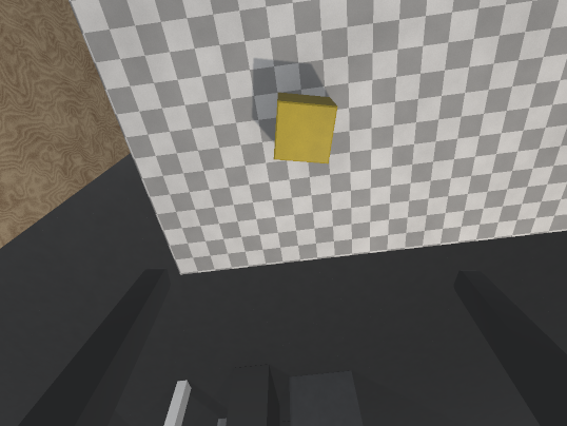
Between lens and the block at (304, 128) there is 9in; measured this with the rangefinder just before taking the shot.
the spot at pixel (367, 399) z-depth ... 81in.
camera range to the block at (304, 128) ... 9in.
